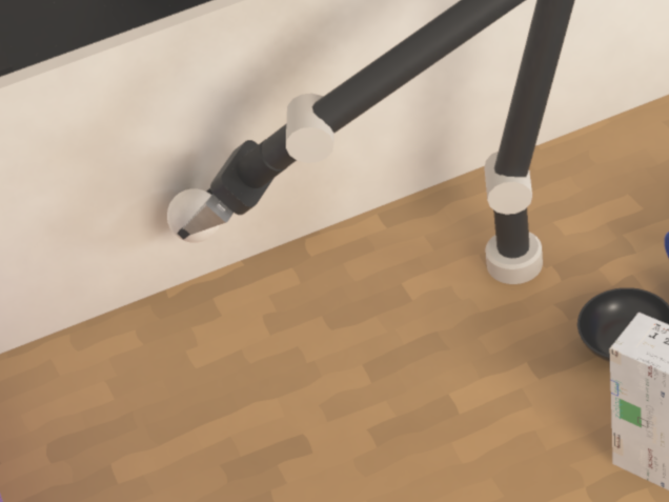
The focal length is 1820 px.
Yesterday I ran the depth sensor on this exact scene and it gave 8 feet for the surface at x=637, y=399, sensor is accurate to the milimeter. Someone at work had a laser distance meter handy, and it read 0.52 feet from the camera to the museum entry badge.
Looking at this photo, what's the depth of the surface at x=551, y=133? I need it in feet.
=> 10
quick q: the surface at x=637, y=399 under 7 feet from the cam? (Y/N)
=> N
